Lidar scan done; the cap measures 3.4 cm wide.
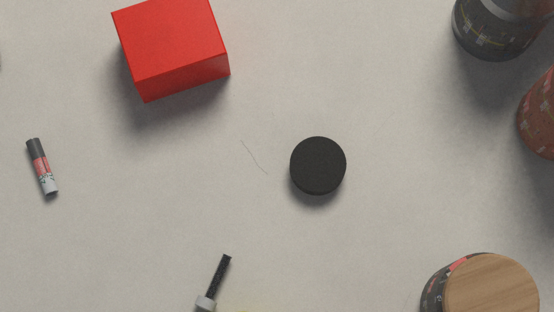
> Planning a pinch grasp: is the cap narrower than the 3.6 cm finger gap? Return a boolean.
True
